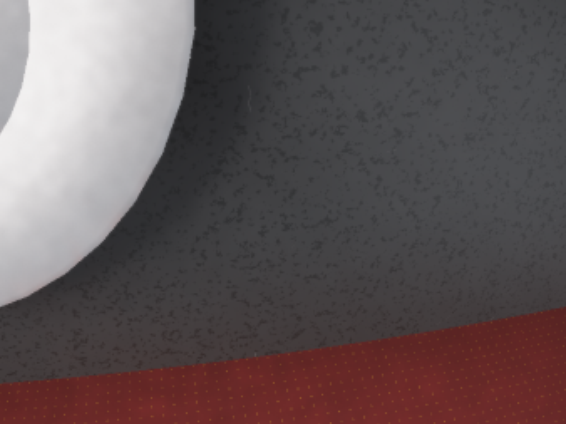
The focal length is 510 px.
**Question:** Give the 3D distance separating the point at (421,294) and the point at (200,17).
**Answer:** I get 0.184 m.

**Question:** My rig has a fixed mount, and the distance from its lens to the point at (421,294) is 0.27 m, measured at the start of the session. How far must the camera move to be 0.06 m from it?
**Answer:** That comes to 0.21 m.

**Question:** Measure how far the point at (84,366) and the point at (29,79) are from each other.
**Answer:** Straight line: 0.162 m.

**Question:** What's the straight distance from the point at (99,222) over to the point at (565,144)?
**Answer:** It comes to 0.218 m.

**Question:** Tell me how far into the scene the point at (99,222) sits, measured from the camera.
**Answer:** The depth is 0.179 m.

